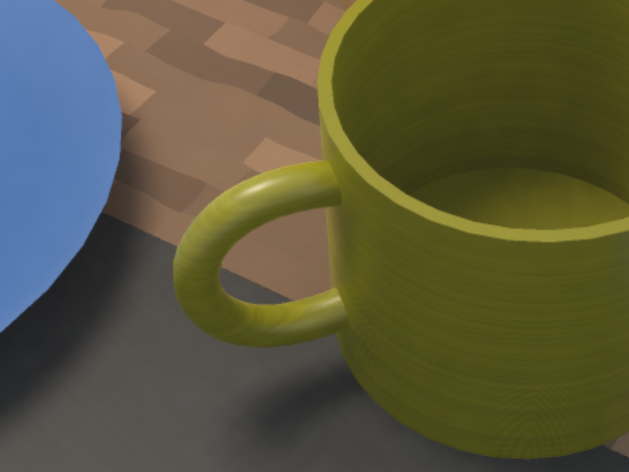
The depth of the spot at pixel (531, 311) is 298 millimetres.
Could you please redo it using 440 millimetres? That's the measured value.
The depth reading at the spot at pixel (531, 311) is 440 millimetres.
